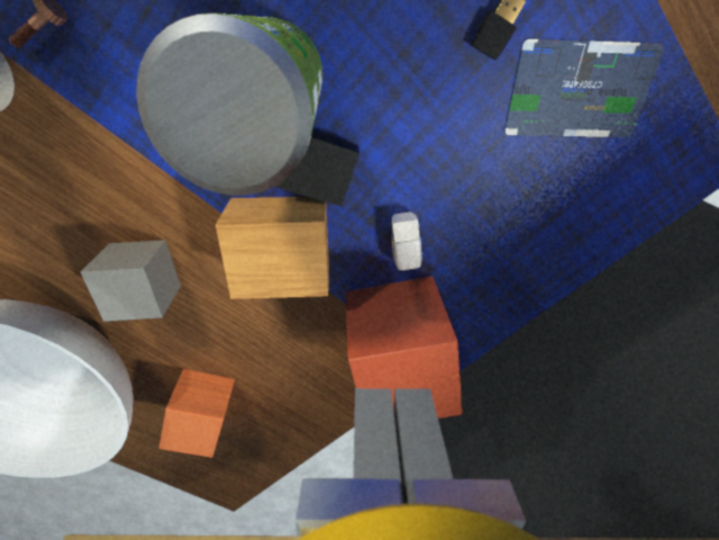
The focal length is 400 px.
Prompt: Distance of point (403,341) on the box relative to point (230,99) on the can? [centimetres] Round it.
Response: 18 cm.

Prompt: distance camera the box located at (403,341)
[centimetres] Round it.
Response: 26 cm.

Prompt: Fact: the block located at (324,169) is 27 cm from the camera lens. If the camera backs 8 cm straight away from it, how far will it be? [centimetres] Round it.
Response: 35 cm.

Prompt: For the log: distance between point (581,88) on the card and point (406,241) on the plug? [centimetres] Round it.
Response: 16 cm.

